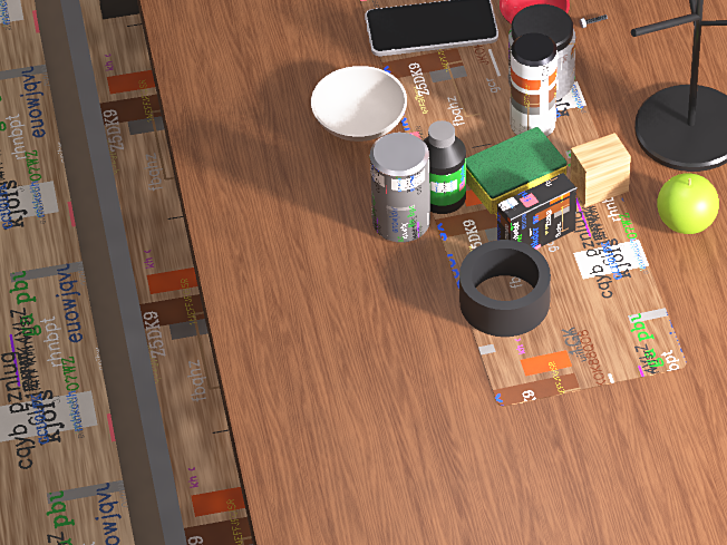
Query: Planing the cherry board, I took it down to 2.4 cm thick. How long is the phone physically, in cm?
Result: 15 cm
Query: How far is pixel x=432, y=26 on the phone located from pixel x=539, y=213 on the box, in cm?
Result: 37 cm
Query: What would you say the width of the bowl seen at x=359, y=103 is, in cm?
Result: 11 cm
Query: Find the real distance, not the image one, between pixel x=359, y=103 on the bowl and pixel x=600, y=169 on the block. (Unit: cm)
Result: 32 cm
